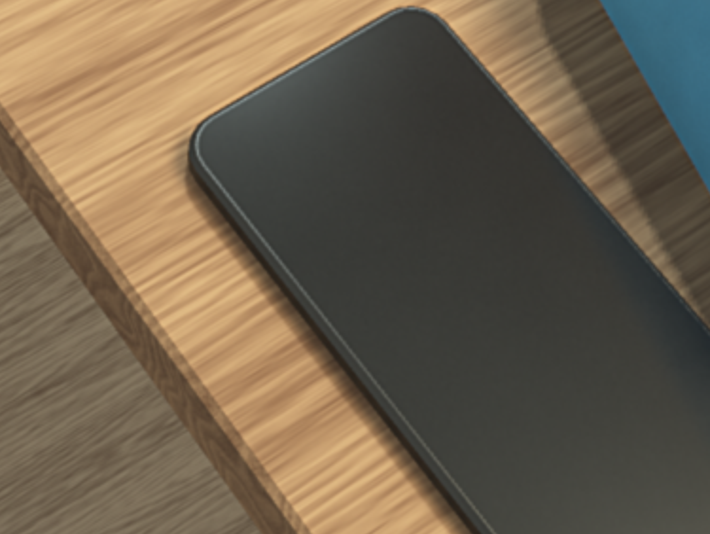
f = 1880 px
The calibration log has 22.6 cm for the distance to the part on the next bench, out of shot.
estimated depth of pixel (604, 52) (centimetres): 45.7
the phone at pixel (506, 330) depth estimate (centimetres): 41.3
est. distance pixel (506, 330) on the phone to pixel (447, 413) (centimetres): 2.4
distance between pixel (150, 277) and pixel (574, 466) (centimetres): 10.1
